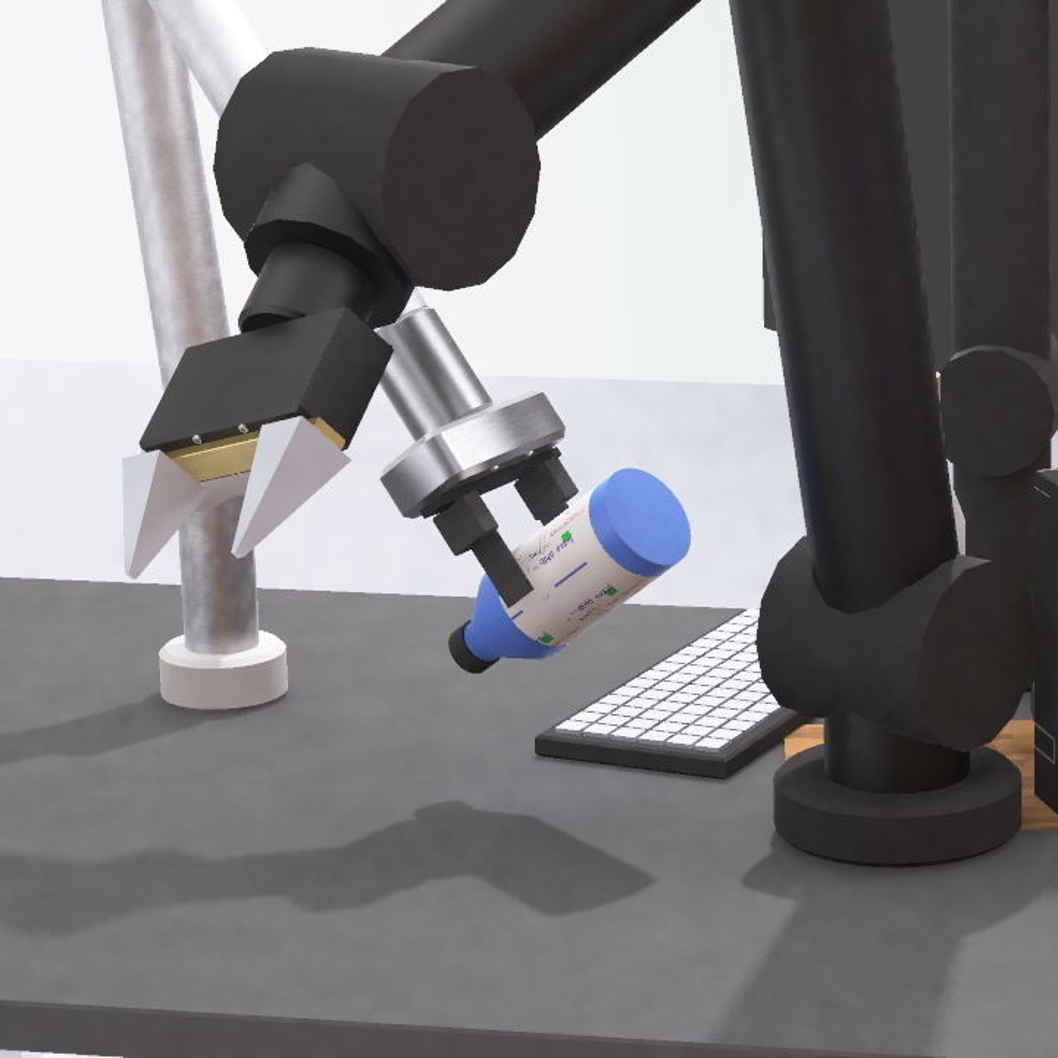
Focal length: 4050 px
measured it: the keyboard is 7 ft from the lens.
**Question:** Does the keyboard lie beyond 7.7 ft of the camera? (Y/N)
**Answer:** N

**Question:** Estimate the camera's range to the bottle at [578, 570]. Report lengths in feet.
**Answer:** around 6.4 ft

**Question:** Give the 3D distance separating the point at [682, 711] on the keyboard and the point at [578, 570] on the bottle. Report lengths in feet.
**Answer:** around 0.6 ft

